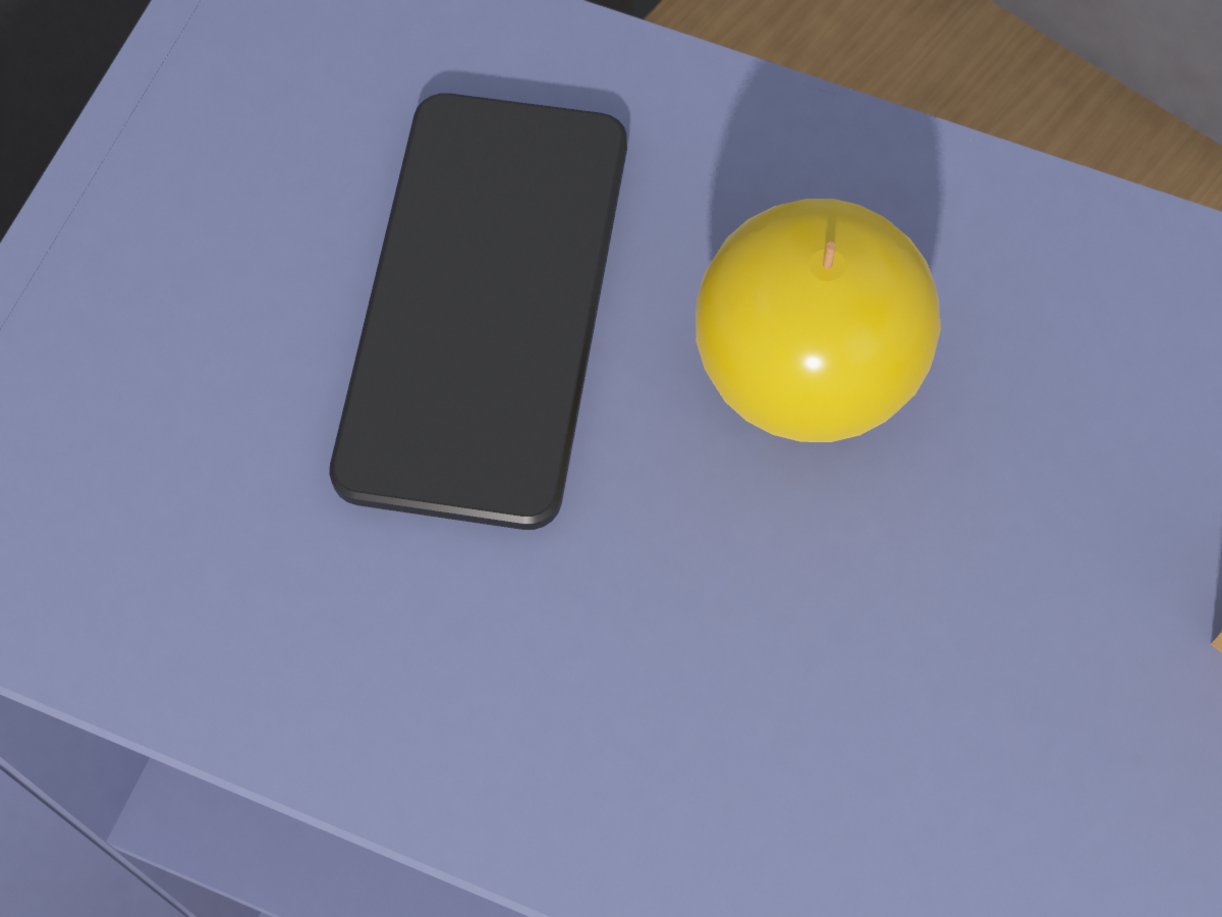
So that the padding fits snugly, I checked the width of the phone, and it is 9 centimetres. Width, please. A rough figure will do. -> 9 centimetres.
